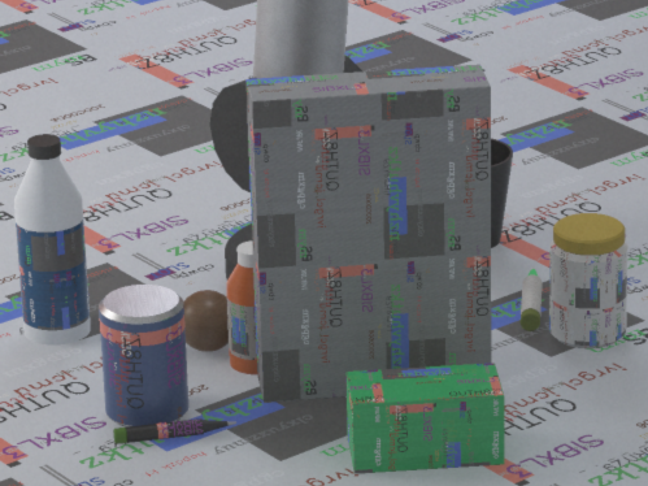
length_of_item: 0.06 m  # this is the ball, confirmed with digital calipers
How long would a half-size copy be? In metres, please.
0.03 metres

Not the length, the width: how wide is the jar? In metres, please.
0.08 metres

